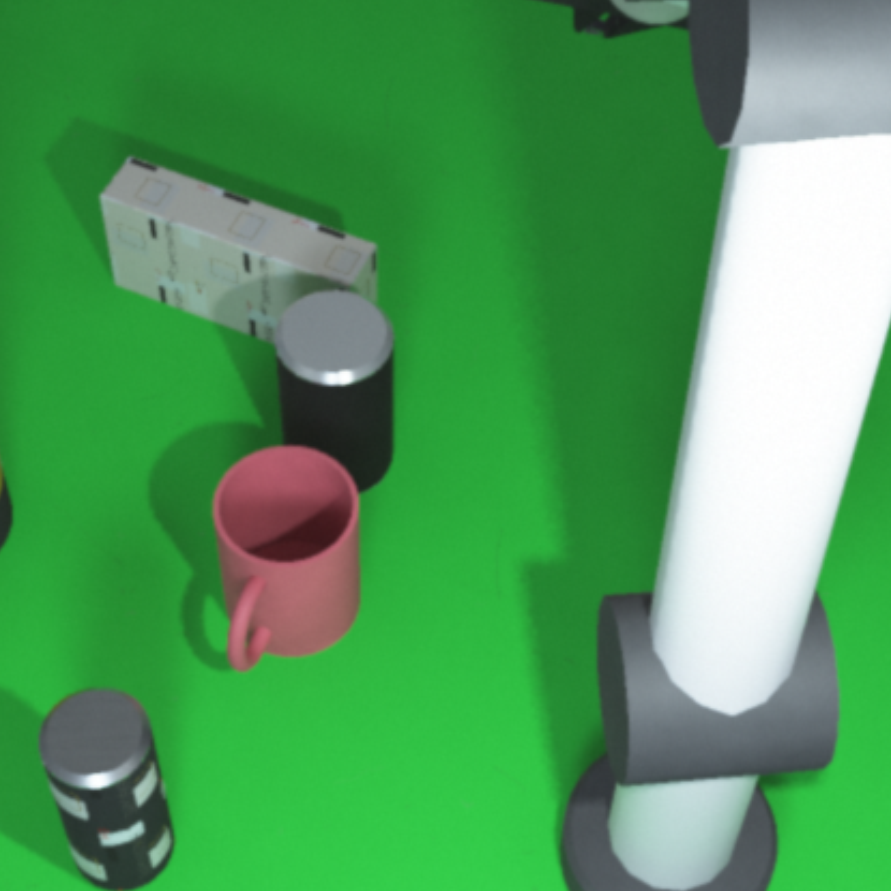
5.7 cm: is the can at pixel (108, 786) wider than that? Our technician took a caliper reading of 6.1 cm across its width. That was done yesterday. yes
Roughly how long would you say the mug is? 14.3 cm end to end.
